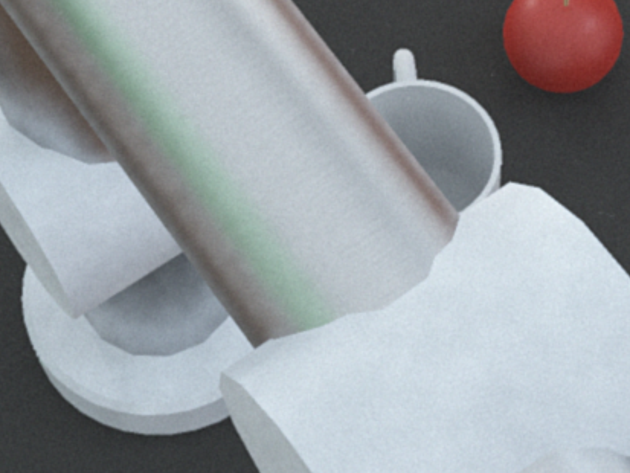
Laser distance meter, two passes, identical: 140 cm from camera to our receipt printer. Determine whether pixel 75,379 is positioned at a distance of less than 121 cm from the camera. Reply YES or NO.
YES
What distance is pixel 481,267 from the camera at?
roughly 64 cm
